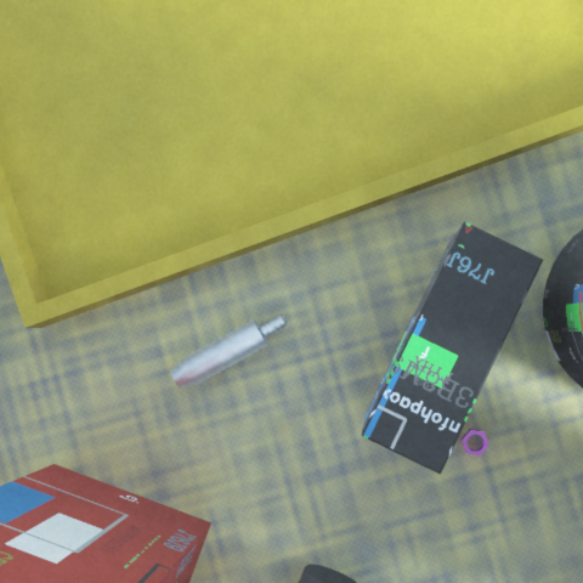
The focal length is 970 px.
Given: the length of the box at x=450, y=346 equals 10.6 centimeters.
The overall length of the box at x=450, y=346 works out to 10.6 centimeters.
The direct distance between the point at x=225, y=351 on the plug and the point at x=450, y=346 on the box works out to 14.5 centimeters.
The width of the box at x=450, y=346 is 4.1 centimeters.
